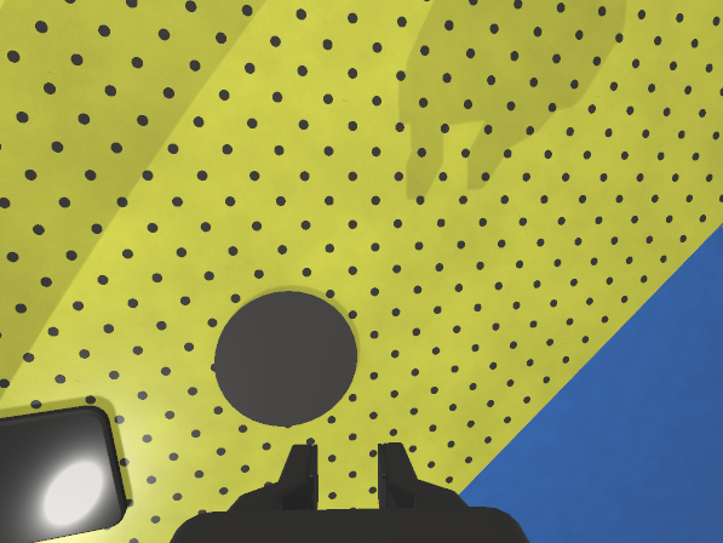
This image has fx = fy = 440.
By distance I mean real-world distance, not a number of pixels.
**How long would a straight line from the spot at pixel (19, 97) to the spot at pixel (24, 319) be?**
0.113 m

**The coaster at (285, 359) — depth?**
0.263 m

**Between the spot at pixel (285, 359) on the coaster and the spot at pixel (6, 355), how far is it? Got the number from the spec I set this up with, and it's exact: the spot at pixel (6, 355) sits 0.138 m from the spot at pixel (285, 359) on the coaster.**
0.138 m

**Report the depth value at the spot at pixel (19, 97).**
0.197 m

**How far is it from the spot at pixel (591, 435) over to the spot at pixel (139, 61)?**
1.436 m

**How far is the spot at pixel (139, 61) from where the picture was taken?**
0.205 m

